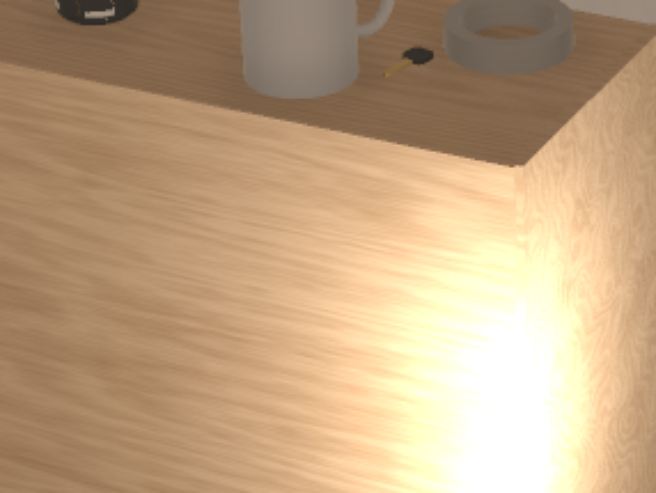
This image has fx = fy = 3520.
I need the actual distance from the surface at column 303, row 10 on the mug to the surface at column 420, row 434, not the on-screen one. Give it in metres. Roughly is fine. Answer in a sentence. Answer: In the real scene, the surface at column 303, row 10 on the mug and the surface at column 420, row 434 are separated by 0.3 metres, point to point.
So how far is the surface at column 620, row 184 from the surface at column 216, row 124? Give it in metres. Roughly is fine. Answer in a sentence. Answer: Measured point to point, the surface at column 620, row 184 and the surface at column 216, row 124 are 0.3 metres apart.
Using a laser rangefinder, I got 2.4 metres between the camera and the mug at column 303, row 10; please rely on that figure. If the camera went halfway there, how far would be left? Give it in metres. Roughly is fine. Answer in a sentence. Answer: That would be 1.2 metres.
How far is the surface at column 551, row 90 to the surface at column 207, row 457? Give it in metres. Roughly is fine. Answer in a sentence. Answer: A string stretched from the surface at column 551, row 90 to the surface at column 207, row 457 would measure 0.4 metres.
